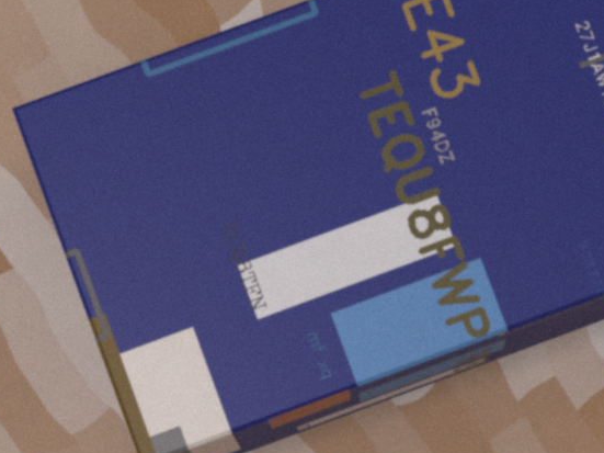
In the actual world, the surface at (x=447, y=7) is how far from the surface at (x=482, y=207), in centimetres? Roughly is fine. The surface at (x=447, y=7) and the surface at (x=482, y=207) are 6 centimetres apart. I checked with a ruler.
6 centimetres.
